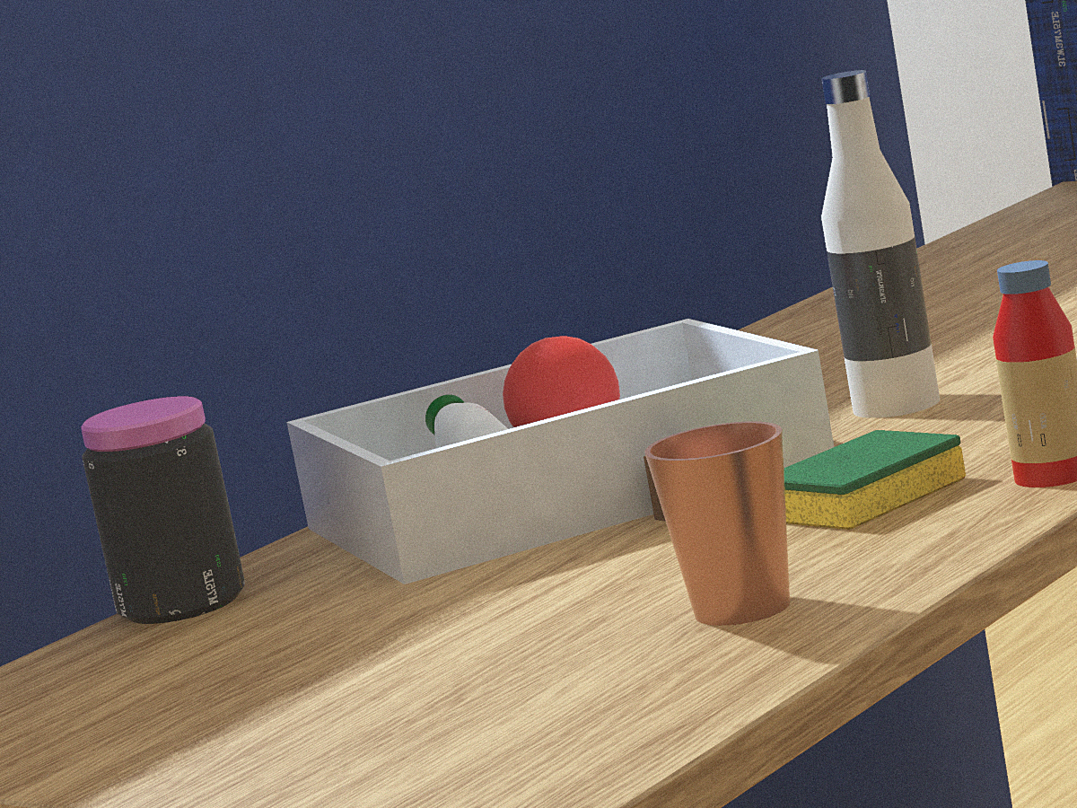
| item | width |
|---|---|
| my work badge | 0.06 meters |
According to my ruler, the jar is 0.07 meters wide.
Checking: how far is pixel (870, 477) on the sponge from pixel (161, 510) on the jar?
0.37 meters
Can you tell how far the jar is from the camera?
1.49 meters
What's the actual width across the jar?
0.07 meters
